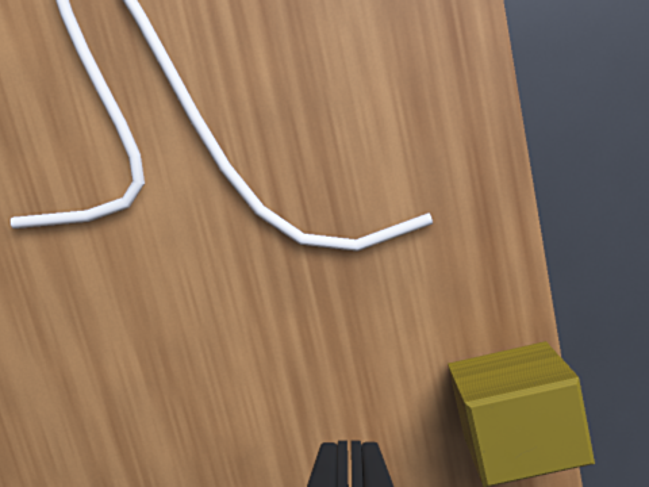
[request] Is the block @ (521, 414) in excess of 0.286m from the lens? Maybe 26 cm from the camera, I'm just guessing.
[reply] no
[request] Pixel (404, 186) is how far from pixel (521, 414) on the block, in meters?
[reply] 0.083m
